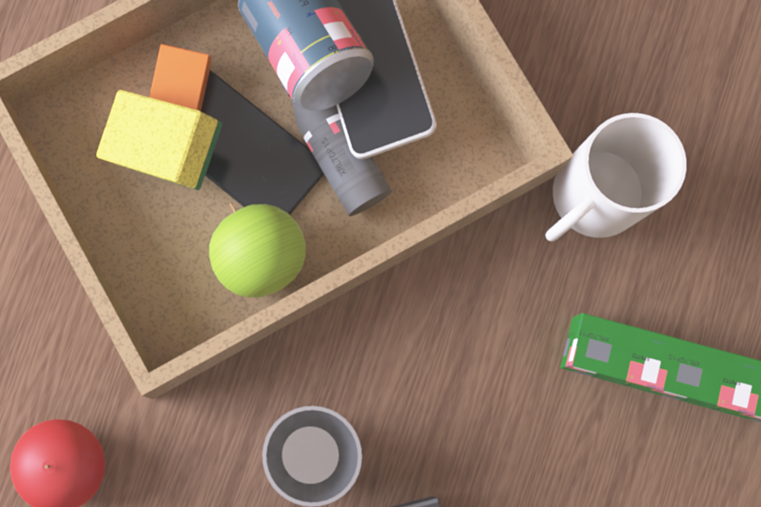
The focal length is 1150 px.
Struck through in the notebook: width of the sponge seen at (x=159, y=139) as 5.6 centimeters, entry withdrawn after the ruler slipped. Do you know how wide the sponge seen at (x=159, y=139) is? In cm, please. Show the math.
Depth ≈ 93.0 cm
Edge pixels: (147, 174), (171, 103)
Apparent span = sqrt((171 - 147)^2 + (174 - 103)^2) = 75 px
Actual span = depth * apparent span / focal length = 93.0 * 75 / 1150 = 6.1 cm
